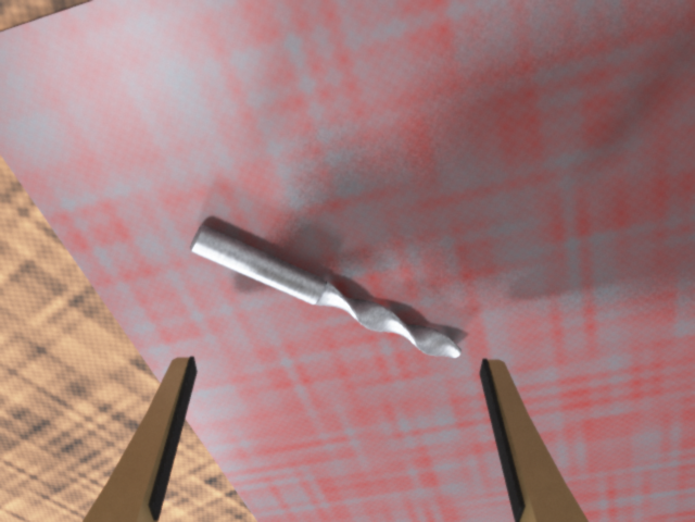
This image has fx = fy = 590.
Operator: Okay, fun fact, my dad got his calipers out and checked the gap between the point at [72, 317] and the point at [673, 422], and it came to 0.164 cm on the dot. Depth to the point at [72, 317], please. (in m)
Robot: 0.147m
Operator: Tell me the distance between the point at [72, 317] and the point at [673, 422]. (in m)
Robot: Roughly 0.164m. The 0.164 cm figure must have the wrong number or unit.
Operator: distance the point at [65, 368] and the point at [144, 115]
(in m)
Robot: 0.08m
